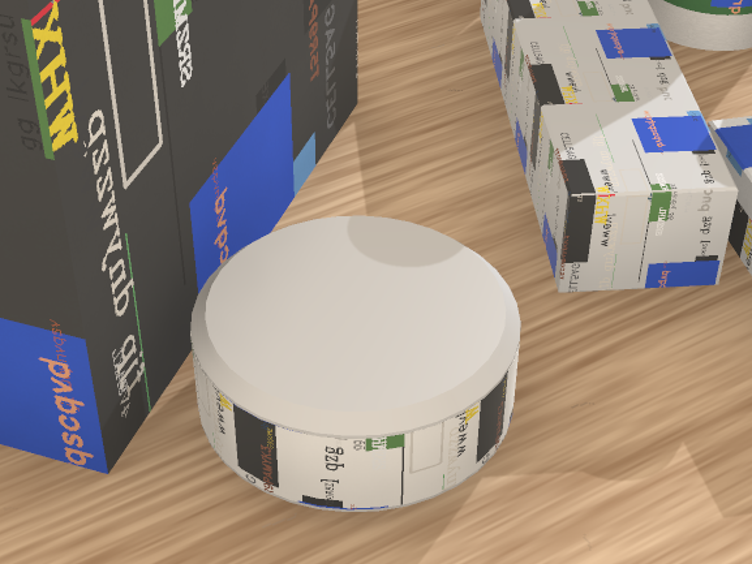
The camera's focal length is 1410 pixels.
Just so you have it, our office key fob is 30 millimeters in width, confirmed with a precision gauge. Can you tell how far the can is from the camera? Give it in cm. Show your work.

Physical size ≈ 8.1 cm
Opposite edges: (193, 364), (516, 364)
Size in pixels = 516 − 193 = 323 px
Distance from the camera = focal length × physical size / size in pixels = 1410 × 8.1 / 323 = 35.4 cm
